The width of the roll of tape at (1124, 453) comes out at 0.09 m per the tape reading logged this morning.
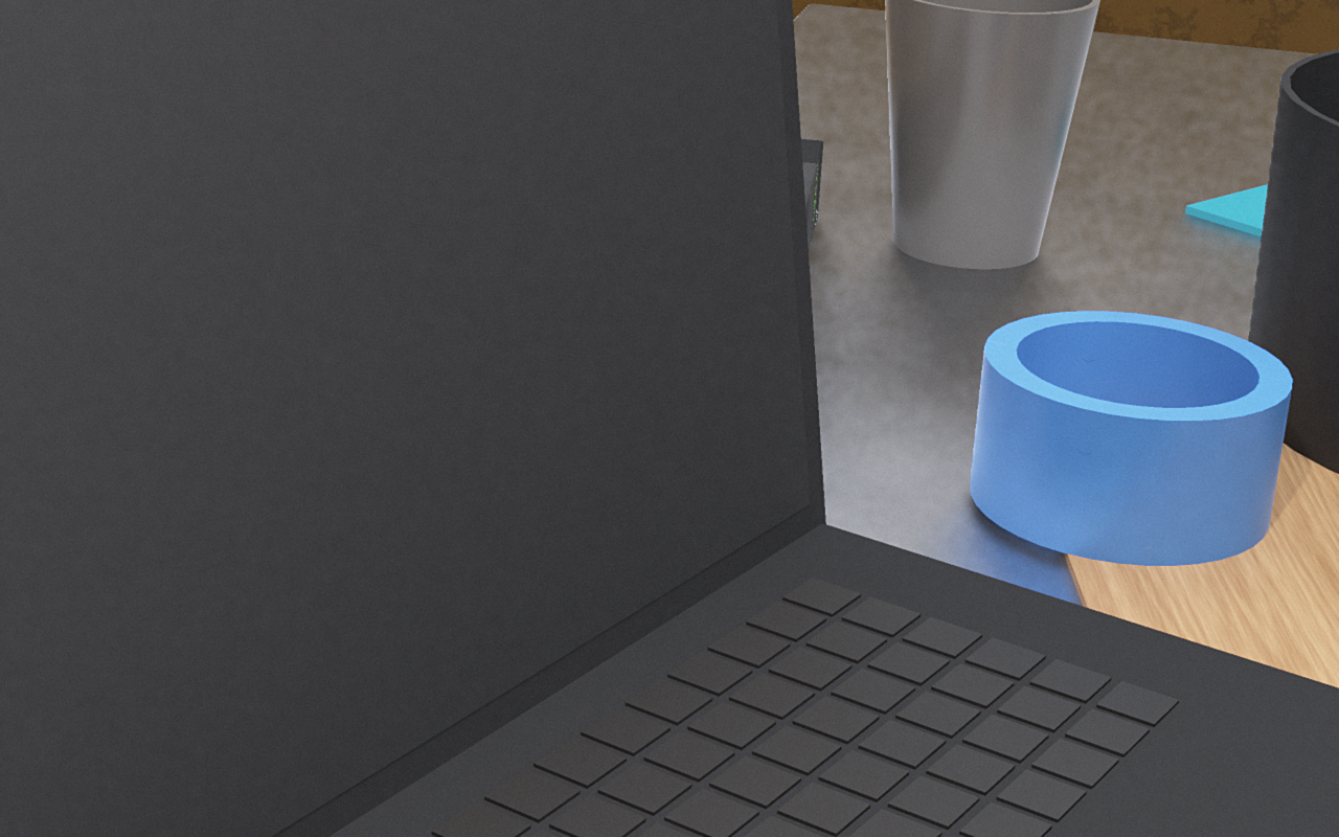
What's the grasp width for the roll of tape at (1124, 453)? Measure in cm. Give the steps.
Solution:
Actual size = 9.0 cm (as stated)
So the width is 9.0 cm.
